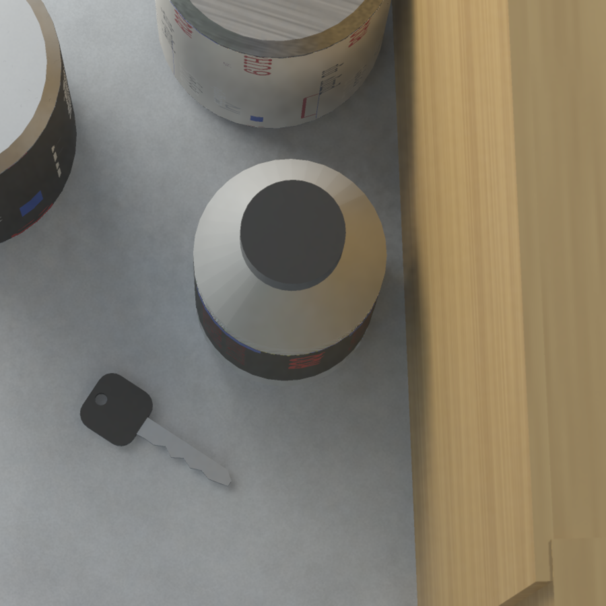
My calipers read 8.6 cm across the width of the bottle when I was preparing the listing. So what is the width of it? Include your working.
Real size ≈ 8.6 cm, as given
There's nothing to calculate: the width is 8.6 cm.
